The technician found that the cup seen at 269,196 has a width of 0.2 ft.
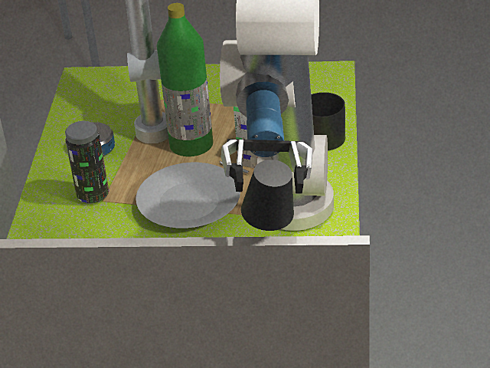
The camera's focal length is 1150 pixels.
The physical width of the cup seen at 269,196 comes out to 0.2 ft.
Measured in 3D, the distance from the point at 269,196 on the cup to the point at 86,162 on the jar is 1.6 ft.
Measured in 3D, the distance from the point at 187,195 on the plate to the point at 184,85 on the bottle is 0.6 ft.
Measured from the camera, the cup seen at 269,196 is 4.8 ft away.
